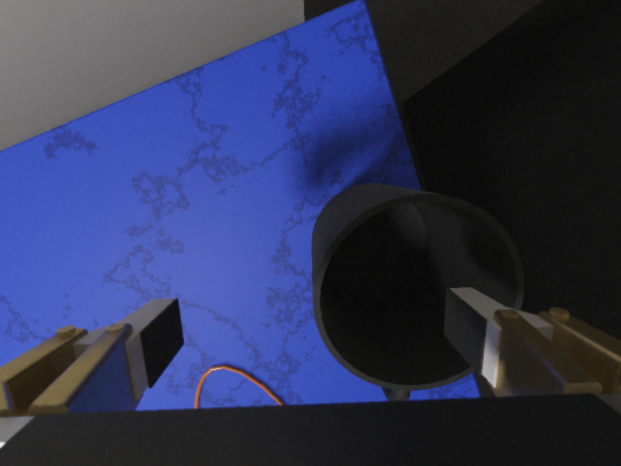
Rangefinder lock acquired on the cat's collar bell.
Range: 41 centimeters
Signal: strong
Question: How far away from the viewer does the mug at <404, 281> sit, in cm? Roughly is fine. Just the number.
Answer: 23

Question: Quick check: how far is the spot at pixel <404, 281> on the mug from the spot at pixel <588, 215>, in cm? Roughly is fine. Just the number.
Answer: 43

